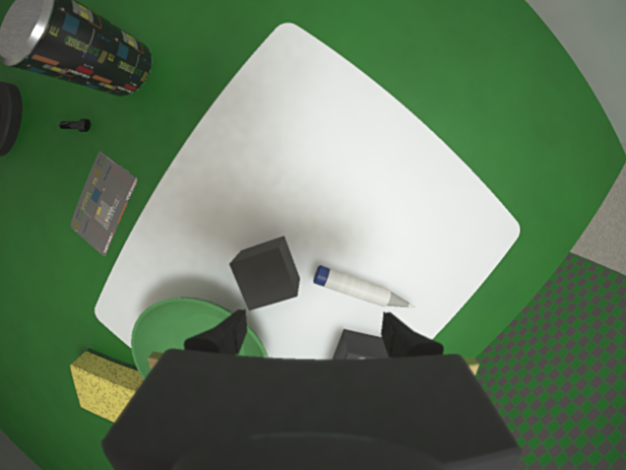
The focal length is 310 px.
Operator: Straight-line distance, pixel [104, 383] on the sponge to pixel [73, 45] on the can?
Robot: approx. 29.7 cm
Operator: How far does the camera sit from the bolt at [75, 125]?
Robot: approx. 22.1 cm
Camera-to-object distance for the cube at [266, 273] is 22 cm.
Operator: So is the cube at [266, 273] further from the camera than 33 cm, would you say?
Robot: nope
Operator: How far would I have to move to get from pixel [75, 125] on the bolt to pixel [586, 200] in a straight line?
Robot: approx. 51.9 cm
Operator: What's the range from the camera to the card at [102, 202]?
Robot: approx. 24.9 cm
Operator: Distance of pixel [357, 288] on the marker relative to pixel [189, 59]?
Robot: approx. 23.8 cm
